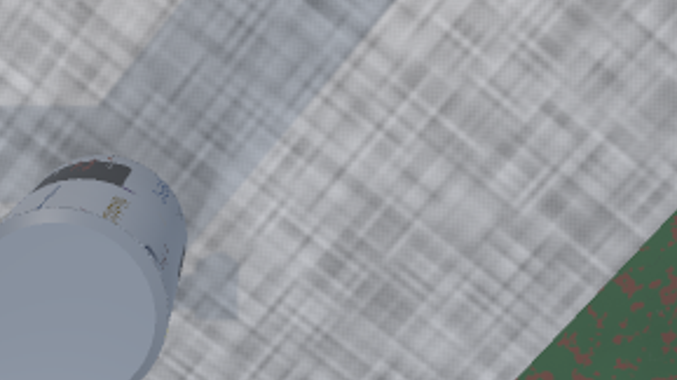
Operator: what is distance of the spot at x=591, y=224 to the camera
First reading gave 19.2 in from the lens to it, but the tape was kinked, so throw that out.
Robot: 17.2 in.
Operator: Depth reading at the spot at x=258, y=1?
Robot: 15.8 in.
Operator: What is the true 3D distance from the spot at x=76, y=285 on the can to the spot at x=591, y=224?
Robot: 9.4 in.
